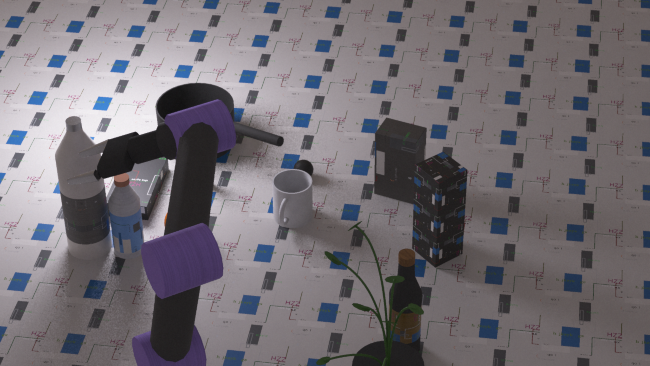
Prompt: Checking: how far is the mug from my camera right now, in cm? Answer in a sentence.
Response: The mug is at a depth of 310 cm.

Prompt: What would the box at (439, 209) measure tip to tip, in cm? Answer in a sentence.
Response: The overall length of the box at (439, 209) works out to 23 cm.

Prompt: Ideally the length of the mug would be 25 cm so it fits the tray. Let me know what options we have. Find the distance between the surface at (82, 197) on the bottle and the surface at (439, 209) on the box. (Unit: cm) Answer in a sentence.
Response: The 3D distance between the surface at (82, 197) on the bottle and the surface at (439, 209) on the box comes to 69 cm.

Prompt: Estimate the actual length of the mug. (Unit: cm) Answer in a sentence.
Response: The span of the mug along its longest direction is 12 cm.

